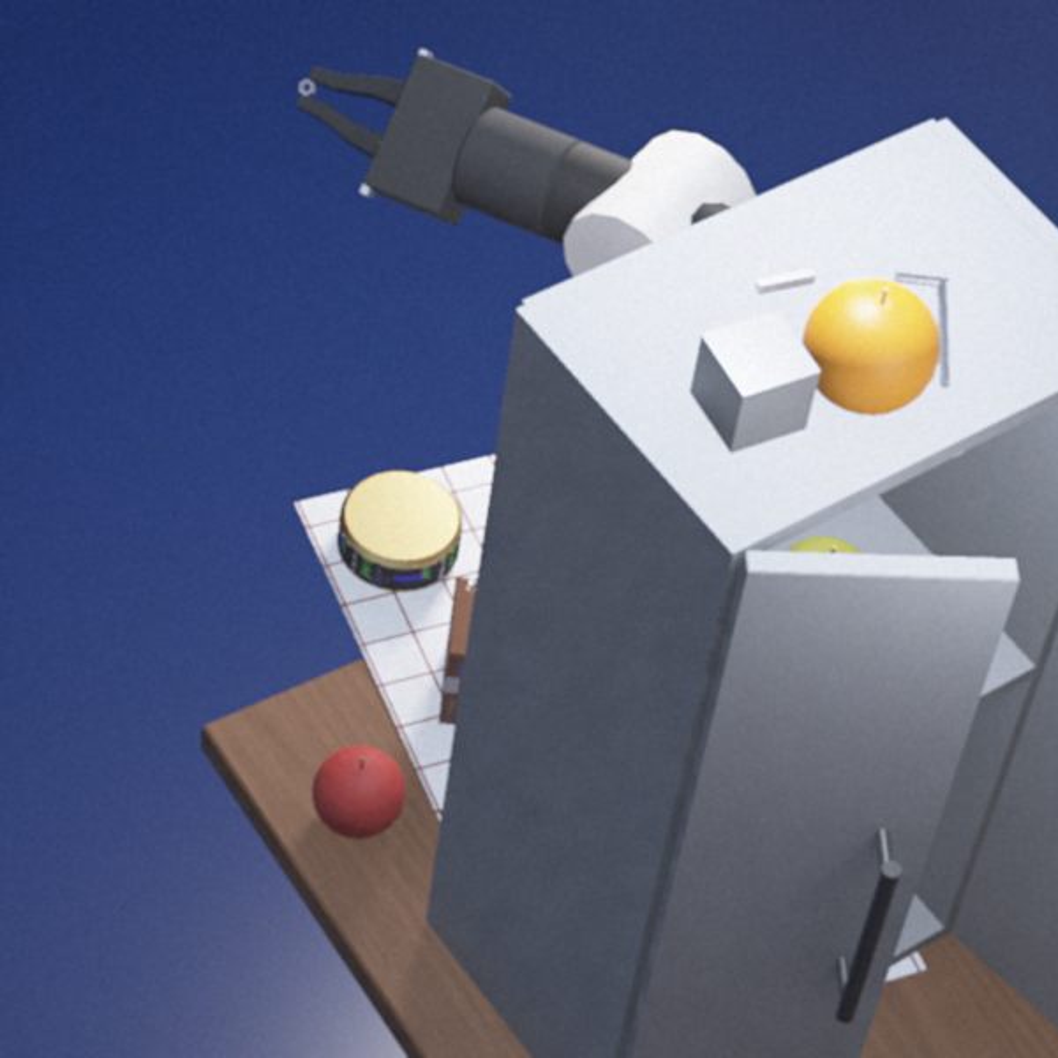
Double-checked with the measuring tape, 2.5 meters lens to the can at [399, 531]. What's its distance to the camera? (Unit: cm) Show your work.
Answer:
Distance ≈ 250.0 cm (as stated)
So the depth is 250.0 cm.
